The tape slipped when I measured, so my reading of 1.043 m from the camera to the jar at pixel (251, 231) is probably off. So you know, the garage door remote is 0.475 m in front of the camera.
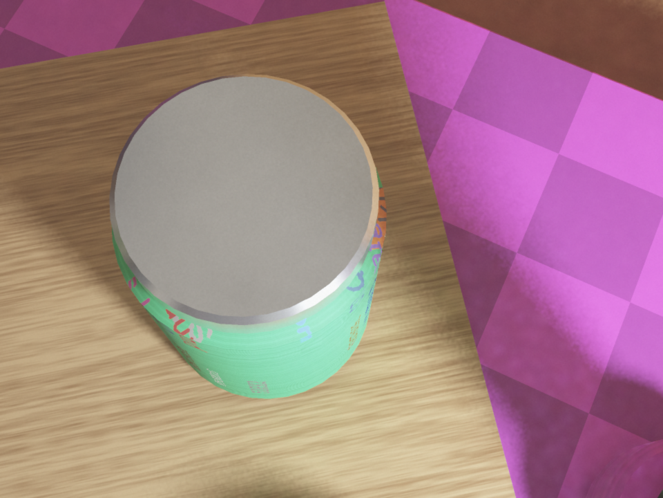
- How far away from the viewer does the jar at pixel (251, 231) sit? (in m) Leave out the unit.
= 0.257
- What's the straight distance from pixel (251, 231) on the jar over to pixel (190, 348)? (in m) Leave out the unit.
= 0.055
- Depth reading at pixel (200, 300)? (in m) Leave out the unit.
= 0.25
